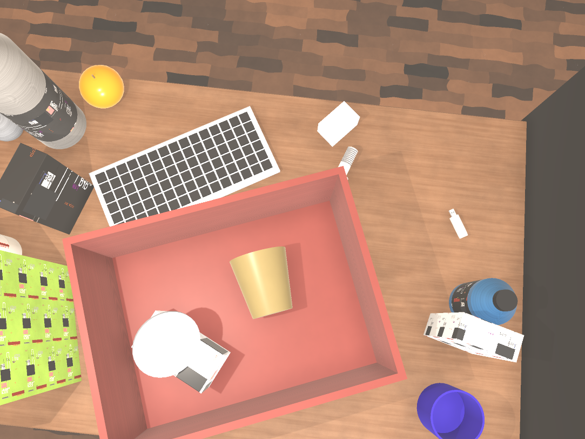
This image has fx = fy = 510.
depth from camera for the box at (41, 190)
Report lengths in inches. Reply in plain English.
The camera is separated from the box at (41, 190) by 29.3 inches.
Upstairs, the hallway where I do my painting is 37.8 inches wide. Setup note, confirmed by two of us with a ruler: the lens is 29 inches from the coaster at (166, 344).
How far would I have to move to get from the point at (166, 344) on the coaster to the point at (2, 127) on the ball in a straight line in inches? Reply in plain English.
From the point at (166, 344) on the coaster to the point at (2, 127) on the ball it is 18.3 inches.
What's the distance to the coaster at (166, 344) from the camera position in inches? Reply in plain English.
The coaster at (166, 344) is at a depth of 29 inches.
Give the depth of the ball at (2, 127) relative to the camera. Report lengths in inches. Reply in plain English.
The camera depth at the ball at (2, 127) is 33.9 inches.
